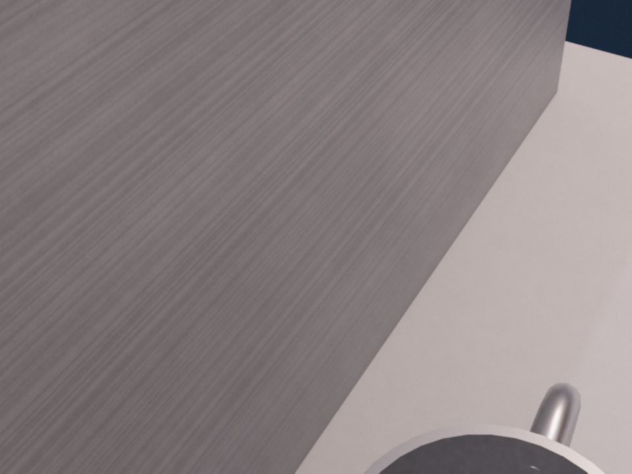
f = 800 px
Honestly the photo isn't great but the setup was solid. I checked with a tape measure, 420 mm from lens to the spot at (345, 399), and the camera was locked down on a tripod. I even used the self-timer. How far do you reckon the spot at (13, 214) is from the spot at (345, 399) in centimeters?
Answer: about 26.5 centimeters
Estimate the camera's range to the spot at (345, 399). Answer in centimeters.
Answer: 42 centimeters
